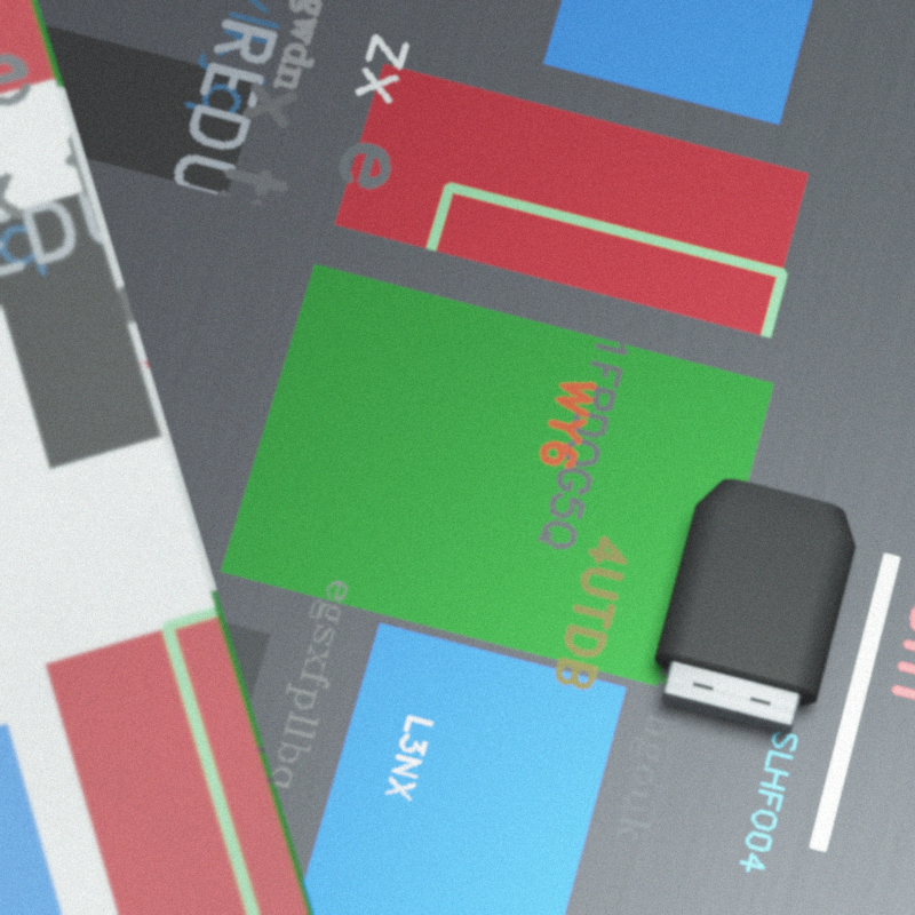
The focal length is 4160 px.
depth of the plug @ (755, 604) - 77.5 cm
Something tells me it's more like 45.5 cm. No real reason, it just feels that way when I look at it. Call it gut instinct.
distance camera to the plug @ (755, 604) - 77.5 cm
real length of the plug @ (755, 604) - 4.5 cm
